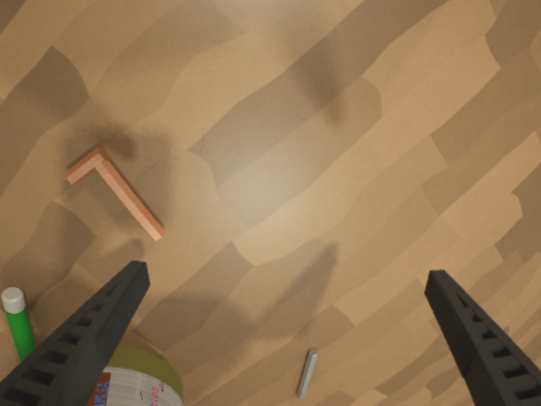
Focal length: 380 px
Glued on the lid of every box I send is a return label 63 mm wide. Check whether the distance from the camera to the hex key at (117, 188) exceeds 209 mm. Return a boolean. False
